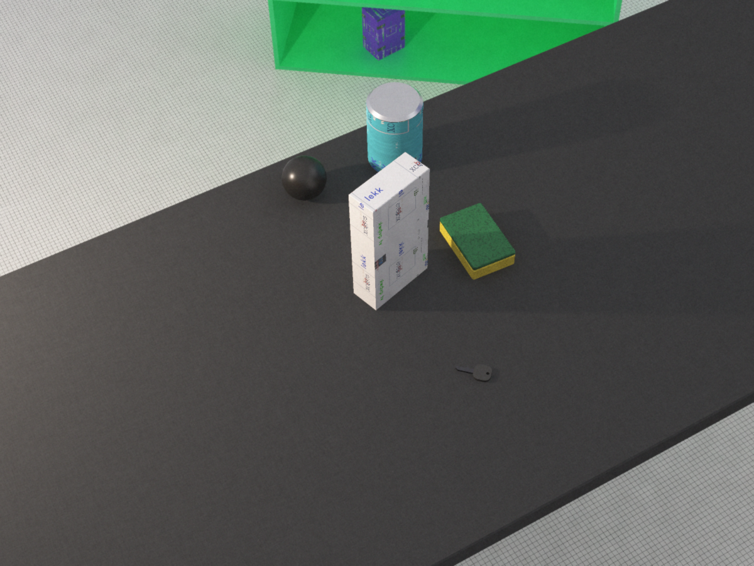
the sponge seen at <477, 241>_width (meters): 0.07
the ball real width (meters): 0.06
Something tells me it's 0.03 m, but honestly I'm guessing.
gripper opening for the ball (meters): 0.06
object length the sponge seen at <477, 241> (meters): 0.1
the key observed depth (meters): 1.46
